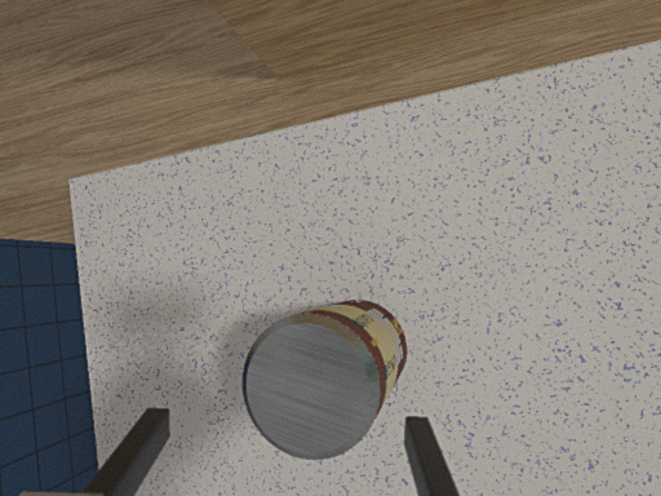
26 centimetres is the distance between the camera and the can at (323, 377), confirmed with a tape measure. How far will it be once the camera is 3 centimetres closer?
23 centimetres
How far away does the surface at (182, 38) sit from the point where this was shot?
~136.2 centimetres
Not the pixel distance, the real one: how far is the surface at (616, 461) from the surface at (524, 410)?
~6.9 centimetres
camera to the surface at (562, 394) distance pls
~36.2 centimetres
